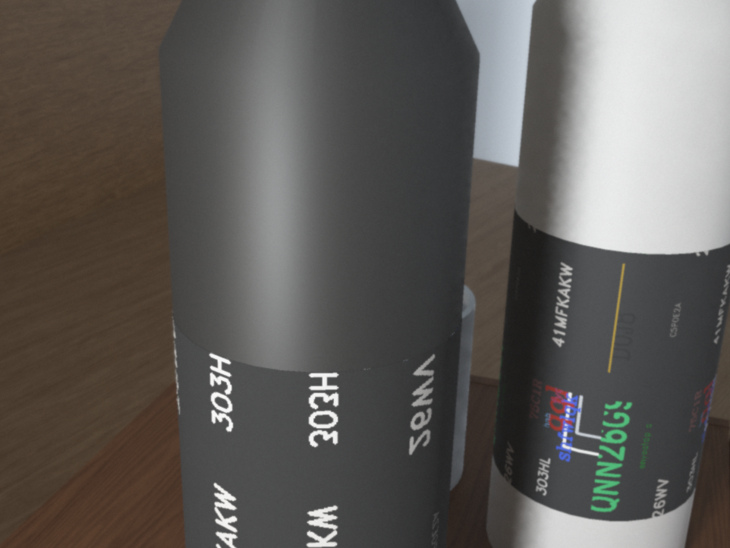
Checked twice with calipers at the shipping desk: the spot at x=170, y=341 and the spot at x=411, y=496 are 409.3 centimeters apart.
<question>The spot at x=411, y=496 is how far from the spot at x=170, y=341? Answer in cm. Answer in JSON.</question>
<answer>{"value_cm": 409.3}</answer>
